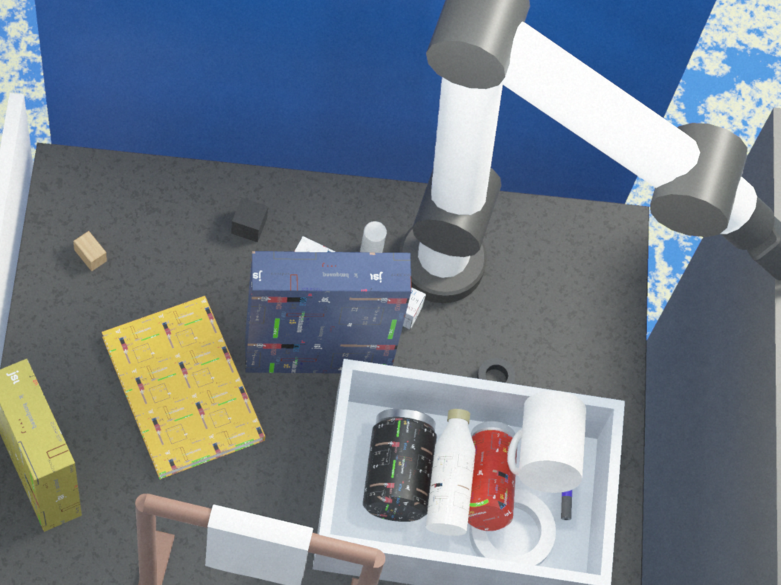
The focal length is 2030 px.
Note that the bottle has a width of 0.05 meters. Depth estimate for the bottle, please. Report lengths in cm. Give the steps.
Actual size ≈ 5.0 cm (your figure)
Edge pixels: (432, 469), (472, 474)
Size in the image = √((472 - 432)² + (474 - 469)²) = 40 px
Distance = focal length · actual size / size in the image = 2030 · 5.0 / 40 = 253.8 cm
